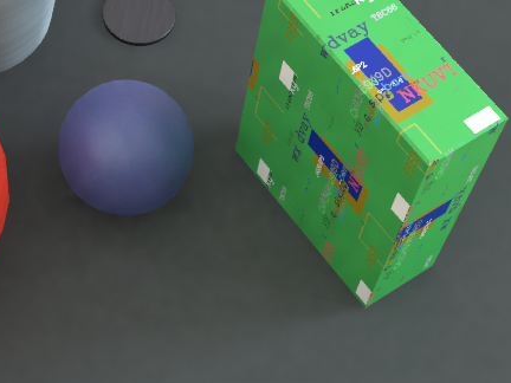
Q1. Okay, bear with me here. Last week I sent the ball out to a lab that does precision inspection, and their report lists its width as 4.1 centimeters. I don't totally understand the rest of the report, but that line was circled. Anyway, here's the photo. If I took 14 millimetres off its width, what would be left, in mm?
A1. 27

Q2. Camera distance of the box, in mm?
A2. 373

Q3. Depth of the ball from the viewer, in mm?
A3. 404

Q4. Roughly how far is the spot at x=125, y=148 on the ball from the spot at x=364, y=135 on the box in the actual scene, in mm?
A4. 74

